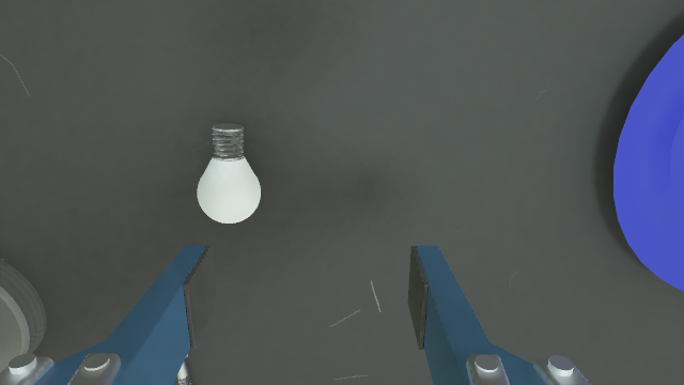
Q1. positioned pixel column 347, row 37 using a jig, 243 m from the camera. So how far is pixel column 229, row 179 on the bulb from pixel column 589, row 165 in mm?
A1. 206mm

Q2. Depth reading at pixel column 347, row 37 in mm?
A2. 243 m can't be right. It looks like about 243mm.

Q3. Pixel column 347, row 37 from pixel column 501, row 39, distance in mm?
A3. 82mm

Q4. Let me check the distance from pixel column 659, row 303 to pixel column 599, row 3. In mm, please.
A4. 195mm

